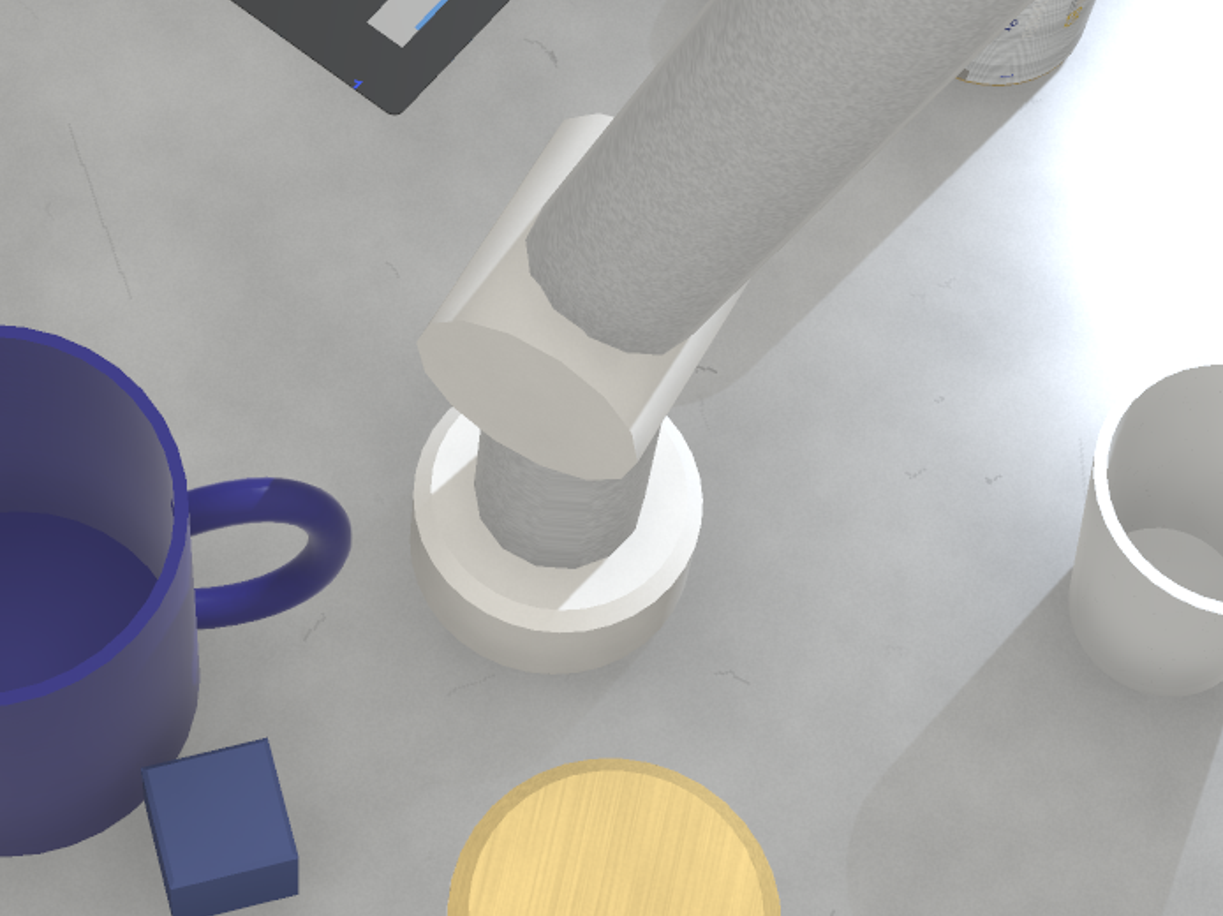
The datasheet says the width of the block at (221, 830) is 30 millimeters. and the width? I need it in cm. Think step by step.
Physical size = 3.0 cm (your figure)
There's nothing to calculate: the width is 3.0 cm.
